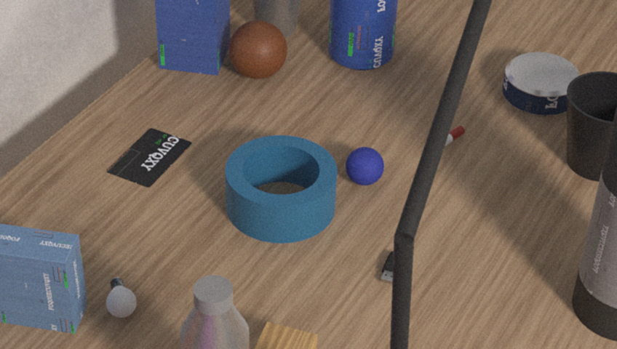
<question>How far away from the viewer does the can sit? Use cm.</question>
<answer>Roughly 135 centimetres.</answer>
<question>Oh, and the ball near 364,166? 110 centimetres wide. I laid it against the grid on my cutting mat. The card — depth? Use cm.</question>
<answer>It's about 128 centimetres away.</answer>
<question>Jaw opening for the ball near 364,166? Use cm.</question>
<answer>It looks closer to 4 centimetres, so I'd double-check that 110 centimetres.</answer>
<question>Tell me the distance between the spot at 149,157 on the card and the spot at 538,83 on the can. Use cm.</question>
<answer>About 44 centimetres apart.</answer>
